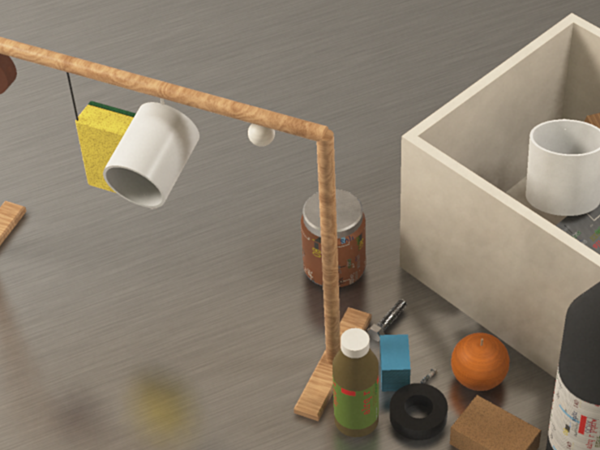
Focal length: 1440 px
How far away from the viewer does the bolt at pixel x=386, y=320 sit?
Estimated at 1.7 metres.

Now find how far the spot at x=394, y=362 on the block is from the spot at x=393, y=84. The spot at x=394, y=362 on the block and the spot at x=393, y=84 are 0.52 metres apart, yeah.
Straight line: 0.52 metres.

